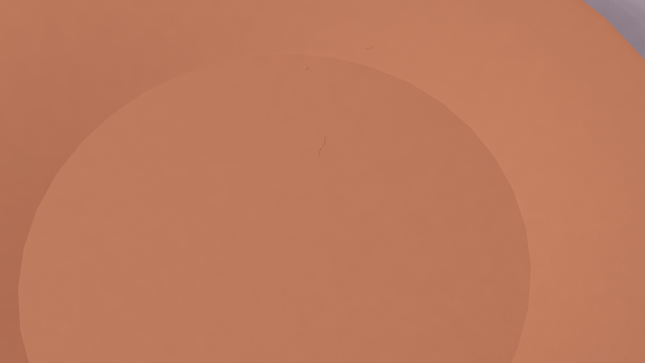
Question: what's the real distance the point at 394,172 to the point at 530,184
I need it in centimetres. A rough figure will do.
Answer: Around 4 cm

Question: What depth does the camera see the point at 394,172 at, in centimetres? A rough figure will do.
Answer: Around 33 cm

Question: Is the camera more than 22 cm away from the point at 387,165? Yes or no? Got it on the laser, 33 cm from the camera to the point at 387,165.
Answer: Yes

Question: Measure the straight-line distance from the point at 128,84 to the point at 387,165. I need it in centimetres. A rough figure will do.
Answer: Around 8 cm

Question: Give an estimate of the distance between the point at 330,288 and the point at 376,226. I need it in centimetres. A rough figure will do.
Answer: Around 2 cm

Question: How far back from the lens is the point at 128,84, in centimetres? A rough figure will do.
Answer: Around 35 cm

